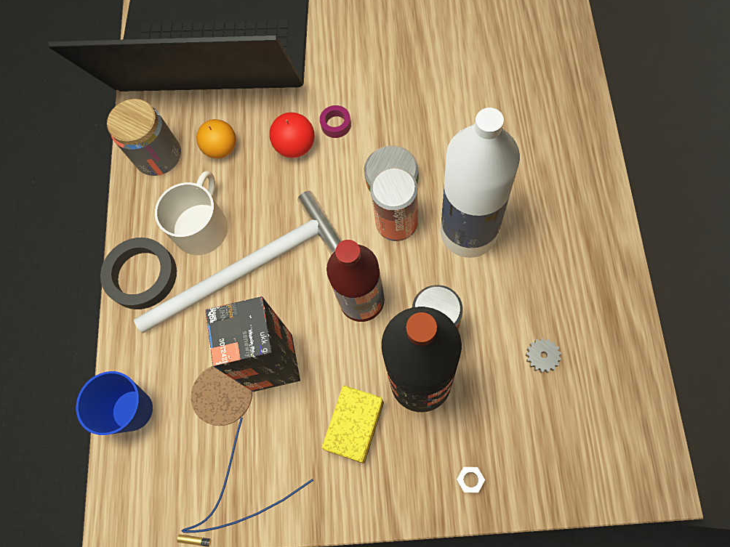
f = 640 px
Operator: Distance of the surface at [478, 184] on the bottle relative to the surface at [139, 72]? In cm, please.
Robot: 60.1 cm.
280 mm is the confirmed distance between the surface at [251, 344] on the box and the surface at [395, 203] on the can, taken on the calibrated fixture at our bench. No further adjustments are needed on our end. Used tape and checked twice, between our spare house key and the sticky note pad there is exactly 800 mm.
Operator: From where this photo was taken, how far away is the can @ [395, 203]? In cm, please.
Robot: 88.6 cm.
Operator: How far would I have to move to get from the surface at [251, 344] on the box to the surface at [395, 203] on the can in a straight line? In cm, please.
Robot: 28 cm.
